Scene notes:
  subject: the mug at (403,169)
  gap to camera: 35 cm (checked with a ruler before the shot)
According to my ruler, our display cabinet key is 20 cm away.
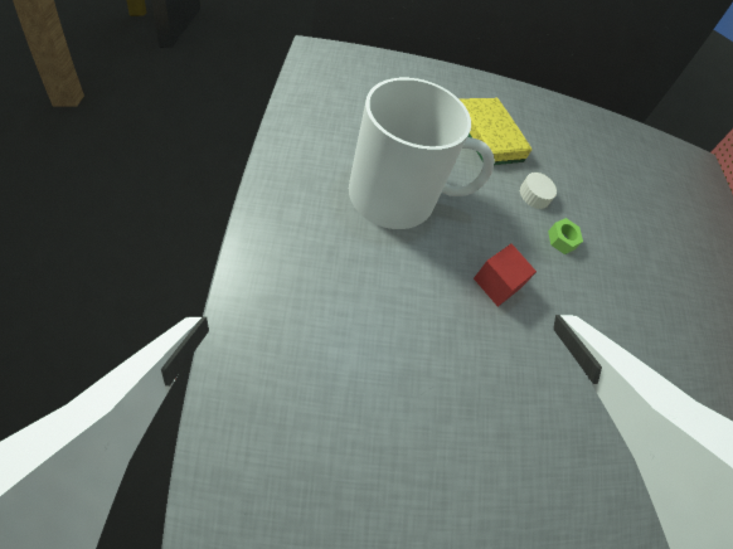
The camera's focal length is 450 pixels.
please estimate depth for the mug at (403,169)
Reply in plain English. The depth of the mug at (403,169) is 35 cm.
